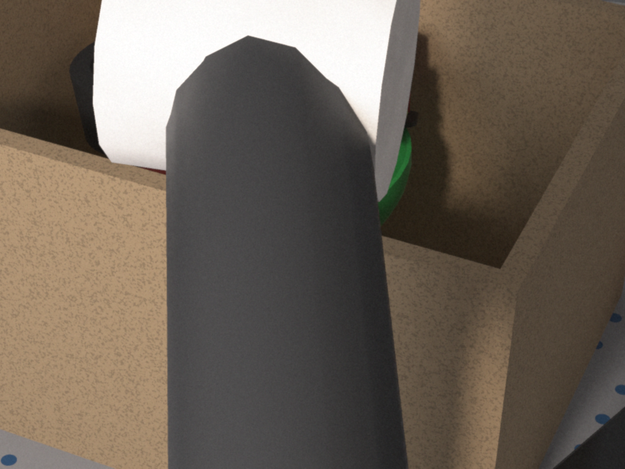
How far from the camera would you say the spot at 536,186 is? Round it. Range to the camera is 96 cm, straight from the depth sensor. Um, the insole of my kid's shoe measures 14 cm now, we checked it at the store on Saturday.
The camera is separated from the spot at 536,186 by 96 cm.
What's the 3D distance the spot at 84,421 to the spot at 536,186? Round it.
A string stretched from the spot at 84,421 to the spot at 536,186 would measure 28 cm.
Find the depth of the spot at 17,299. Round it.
The spot at 17,299 sits 83 cm from the camera.
